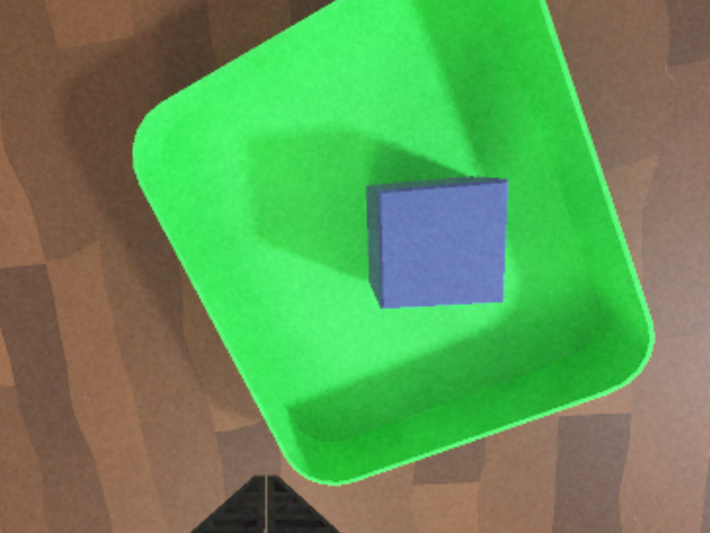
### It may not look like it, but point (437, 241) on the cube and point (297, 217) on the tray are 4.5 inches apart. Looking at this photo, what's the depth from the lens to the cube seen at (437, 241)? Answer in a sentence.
It's 12.2 inches away.

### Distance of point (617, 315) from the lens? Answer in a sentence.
The depth is 15.2 inches.

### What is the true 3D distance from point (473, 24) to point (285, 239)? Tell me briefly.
Straight line: 7.5 inches.

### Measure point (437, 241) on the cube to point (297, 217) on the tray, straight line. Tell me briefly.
4.5 inches, as you mentioned.

